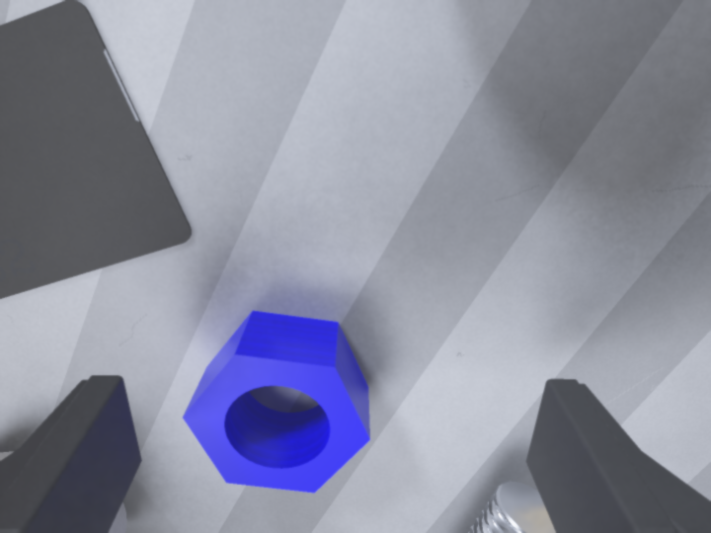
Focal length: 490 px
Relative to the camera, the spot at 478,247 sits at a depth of 11.8 cm.
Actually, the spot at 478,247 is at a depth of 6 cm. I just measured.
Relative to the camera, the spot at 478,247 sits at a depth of 6 cm.
